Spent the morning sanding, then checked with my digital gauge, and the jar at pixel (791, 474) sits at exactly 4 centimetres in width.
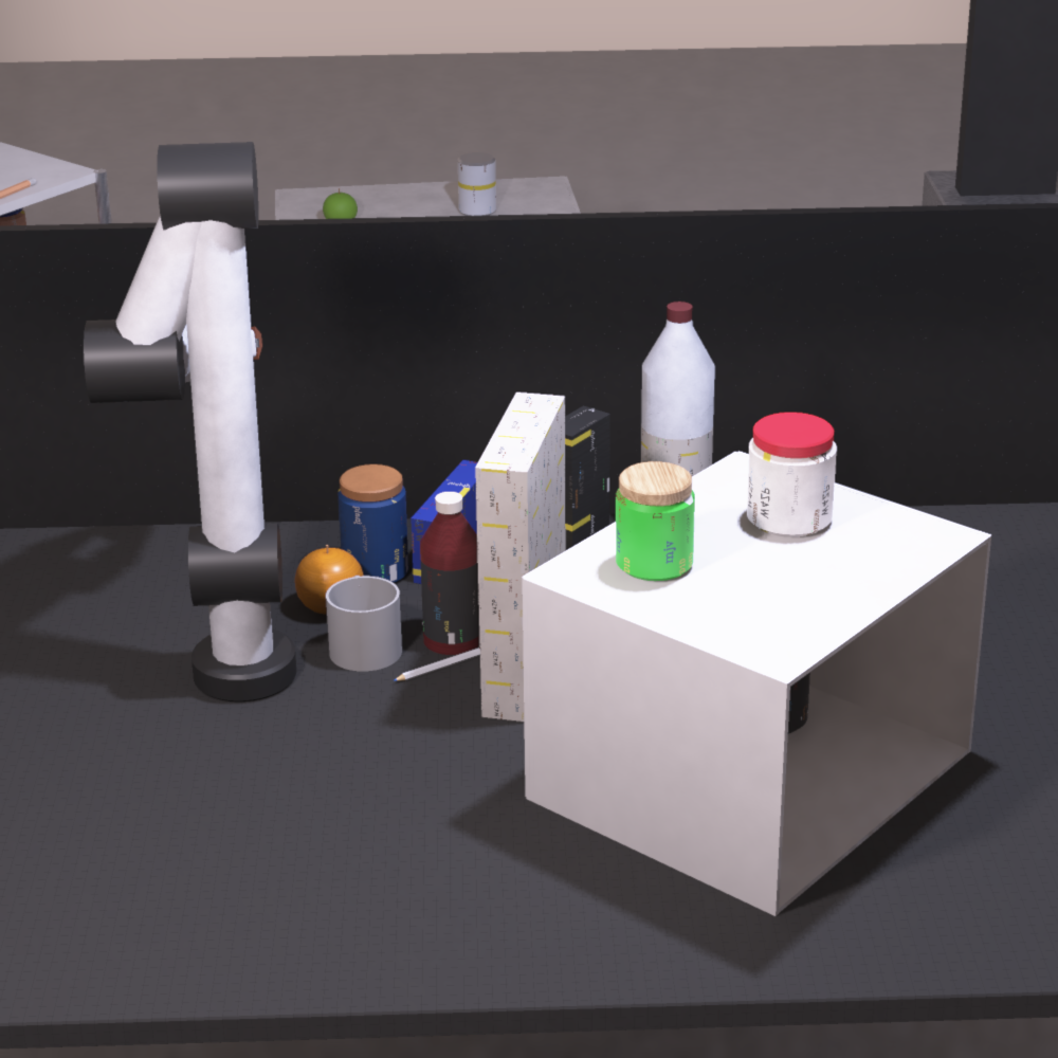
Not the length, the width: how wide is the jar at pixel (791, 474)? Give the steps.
Real size = 4.0 cm, as given
There's nothing to calculate: the width is 4.0 cm.
